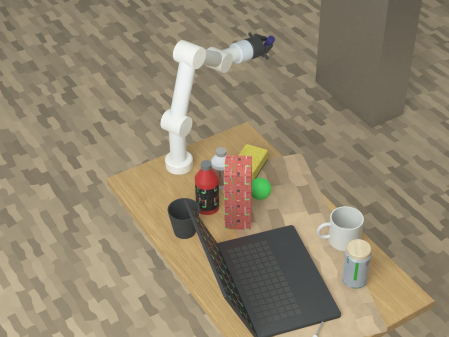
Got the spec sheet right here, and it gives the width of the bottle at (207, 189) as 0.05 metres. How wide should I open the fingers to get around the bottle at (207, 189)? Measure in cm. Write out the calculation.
True size ~ 5.0 cm, as given
So the width is 5.0 cm.
